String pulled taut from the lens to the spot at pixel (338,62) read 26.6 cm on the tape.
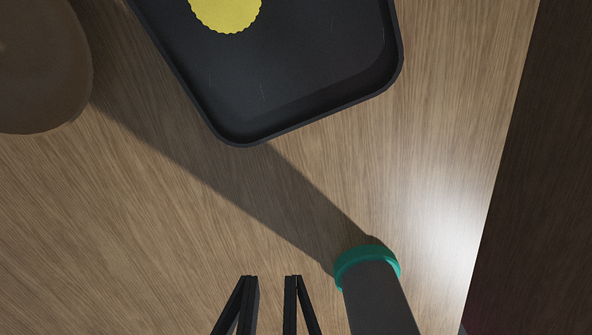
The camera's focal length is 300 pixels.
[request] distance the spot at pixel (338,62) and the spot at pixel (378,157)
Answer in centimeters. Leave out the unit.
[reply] 11.3
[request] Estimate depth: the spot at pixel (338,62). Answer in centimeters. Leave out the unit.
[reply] 26.6
